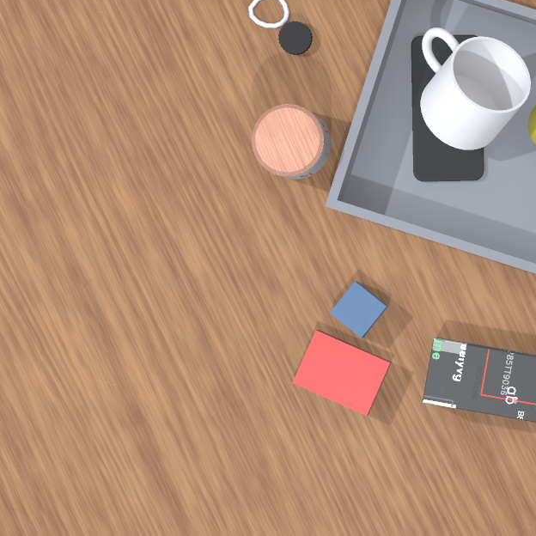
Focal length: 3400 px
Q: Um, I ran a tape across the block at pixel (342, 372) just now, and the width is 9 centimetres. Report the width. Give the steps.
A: Physical size ≈ 9.0 cm (from the question)
Answer: 9.0 cm
